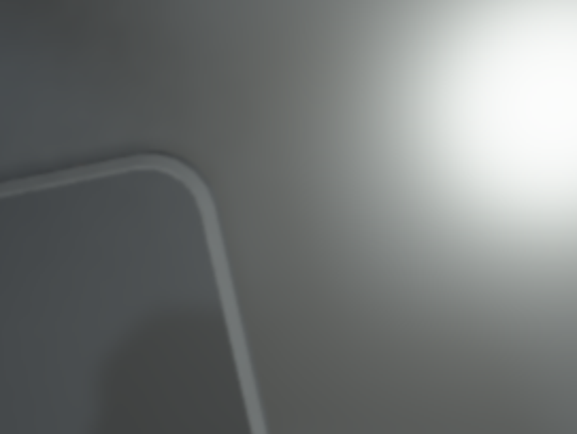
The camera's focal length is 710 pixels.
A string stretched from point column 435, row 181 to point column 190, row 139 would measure 3.9cm.
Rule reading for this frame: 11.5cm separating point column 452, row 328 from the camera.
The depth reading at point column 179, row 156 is 10.9cm.
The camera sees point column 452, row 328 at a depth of 11.5cm.
